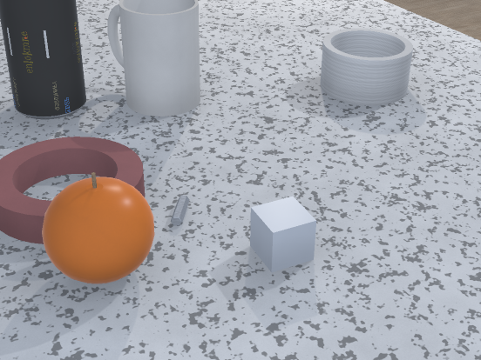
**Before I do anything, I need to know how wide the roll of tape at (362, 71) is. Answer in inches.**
3

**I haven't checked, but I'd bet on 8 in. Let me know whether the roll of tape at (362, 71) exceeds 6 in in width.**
no

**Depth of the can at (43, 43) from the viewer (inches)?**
24

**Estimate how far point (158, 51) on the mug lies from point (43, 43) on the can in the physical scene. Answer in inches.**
4

